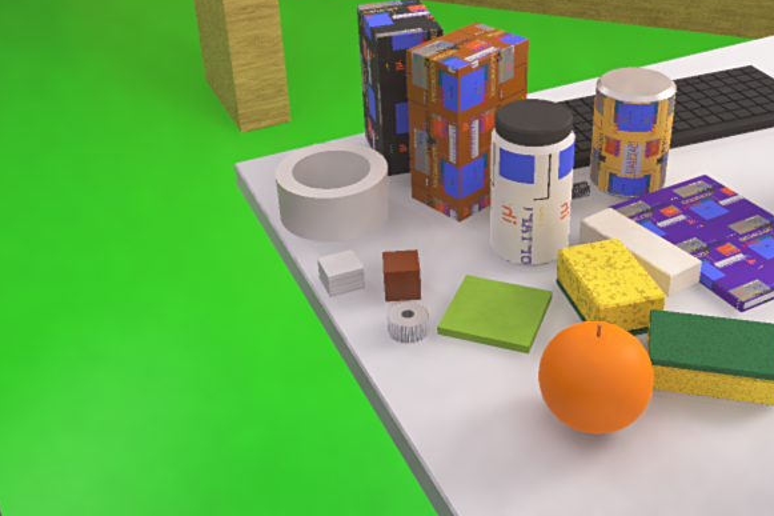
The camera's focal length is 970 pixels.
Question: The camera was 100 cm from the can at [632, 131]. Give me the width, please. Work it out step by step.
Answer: Distance ≈ 100.0 cm (given)
Edge pixels: (593, 130), (669, 136)
Apparent span = √((669 − 593)² + (136 − 130)²) = 76 px
Physical span = distance × apparent span / focal length = 100.0 × 76 / 970 = 7.8 cm
